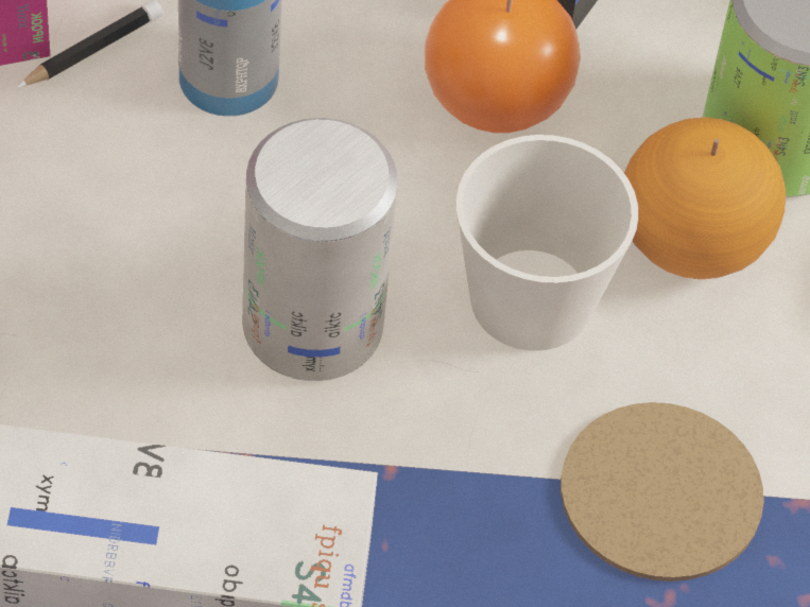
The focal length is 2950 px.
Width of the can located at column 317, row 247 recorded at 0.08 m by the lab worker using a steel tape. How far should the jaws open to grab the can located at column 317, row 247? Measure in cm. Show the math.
Real size ≈ 8.0 cm (from the question)
So the width is 8.0 cm.
